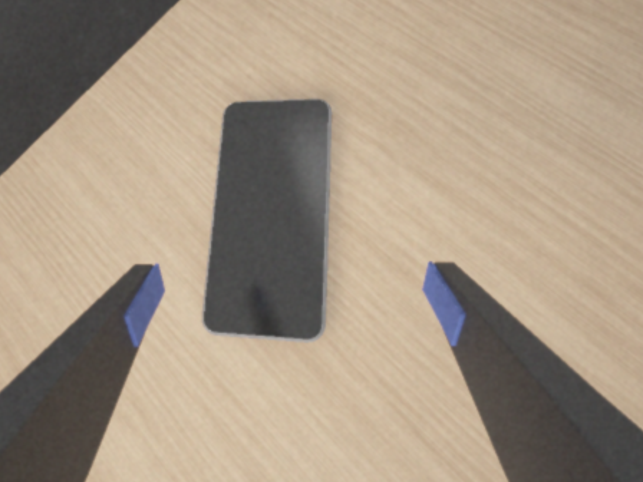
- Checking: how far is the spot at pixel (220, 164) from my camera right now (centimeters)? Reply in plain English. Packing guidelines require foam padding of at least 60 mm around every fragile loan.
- The spot at pixel (220, 164) sits 20.4cm from the camera.
